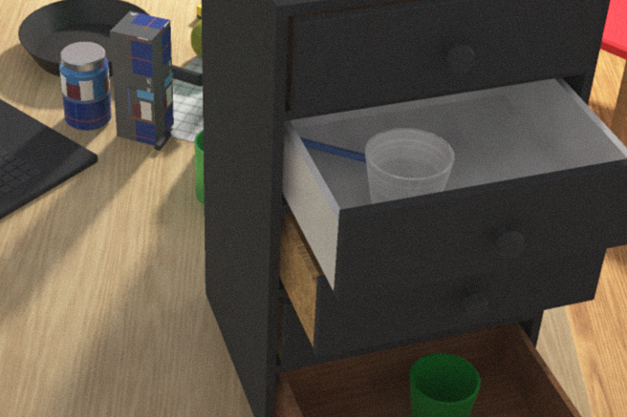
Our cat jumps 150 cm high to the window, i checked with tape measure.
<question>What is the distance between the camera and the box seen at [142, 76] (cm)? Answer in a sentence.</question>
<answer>Relative to the camera, the box seen at [142, 76] sits at a depth of 186 cm.</answer>
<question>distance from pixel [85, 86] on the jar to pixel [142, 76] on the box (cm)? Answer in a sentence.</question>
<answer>Going straight from pixel [85, 86] on the jar to pixel [142, 76] on the box covers 11 cm.</answer>
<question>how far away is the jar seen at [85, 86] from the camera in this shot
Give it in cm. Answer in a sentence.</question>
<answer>Measured from the camera, the jar seen at [85, 86] is 190 cm away.</answer>
